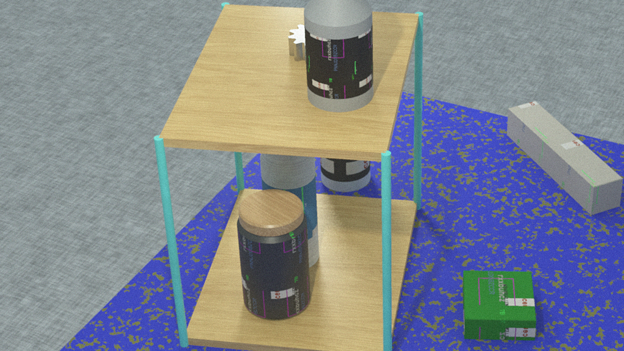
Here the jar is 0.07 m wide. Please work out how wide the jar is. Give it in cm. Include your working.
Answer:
Actual size ≈ 7.0 cm (given)
No estimate is needed, so the answer is 7.0 cm.
